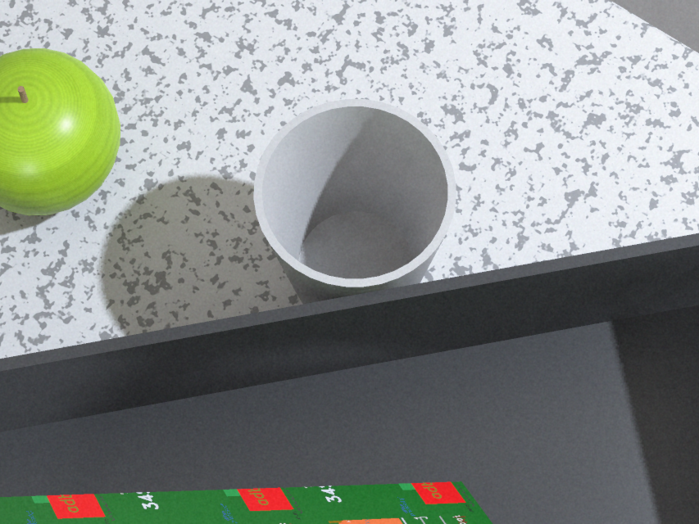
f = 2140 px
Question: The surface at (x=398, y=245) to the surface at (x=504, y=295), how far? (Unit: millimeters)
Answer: roughly 76 millimeters

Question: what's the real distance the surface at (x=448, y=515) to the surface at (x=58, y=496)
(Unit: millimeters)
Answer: Roughly 139 millimeters in a straight line.

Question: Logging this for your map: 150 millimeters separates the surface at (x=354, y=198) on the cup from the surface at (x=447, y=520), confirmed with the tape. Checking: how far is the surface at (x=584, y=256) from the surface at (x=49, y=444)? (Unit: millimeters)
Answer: It comes to 216 millimeters.

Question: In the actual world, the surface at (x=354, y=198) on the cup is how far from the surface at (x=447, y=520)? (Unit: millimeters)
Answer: Using the given value, 150 millimeters.

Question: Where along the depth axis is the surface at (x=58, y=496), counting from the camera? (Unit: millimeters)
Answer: 691 millimeters from the camera.

